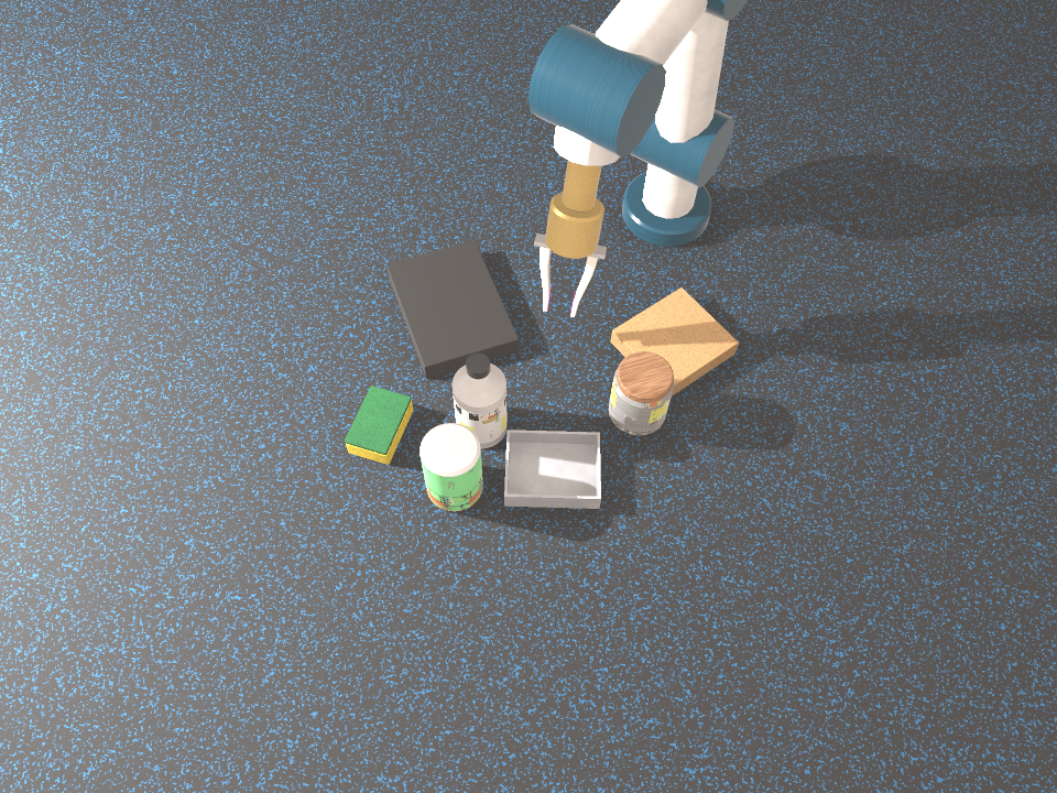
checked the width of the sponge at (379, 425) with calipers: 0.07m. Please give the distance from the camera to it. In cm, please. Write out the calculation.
Actual size ≈ 7.0 cm (from the question)
Edges: (357, 415), (401, 434)
Size in pixels = √((401 - 357)² + (434 - 415)²) = 48 px
Focal length ≈ 900 px
Depth = focal length × actual size / size in pixels = 900 × 7.0 / 48 = 131.2 cm
